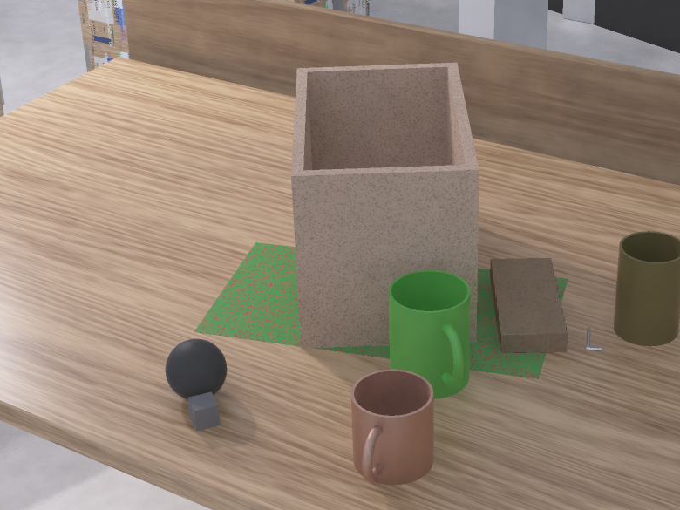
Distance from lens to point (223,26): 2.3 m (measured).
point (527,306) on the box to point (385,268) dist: 0.18 m
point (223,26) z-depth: 2.3 m
